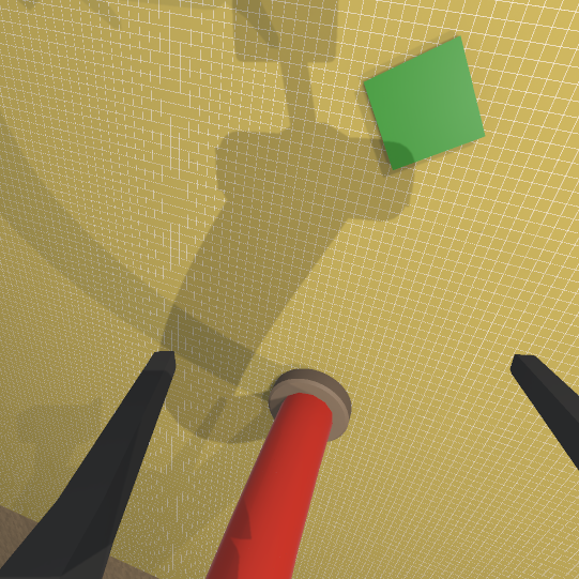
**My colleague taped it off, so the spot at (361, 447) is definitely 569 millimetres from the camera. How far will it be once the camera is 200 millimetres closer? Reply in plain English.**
It works out to 369 millimetres.

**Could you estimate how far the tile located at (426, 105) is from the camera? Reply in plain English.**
346 millimetres.

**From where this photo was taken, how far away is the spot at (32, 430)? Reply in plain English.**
Depth: 827 millimetres.

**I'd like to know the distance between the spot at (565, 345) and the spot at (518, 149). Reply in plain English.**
I get 203 millimetres.

